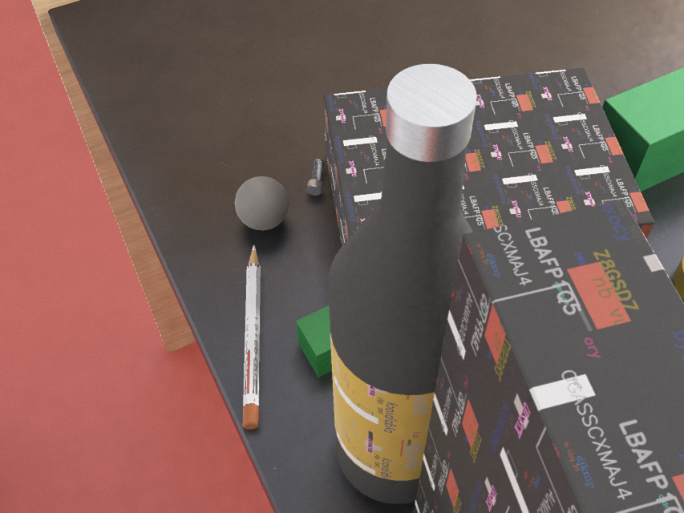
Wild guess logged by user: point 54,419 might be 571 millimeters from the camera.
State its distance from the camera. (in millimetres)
1245
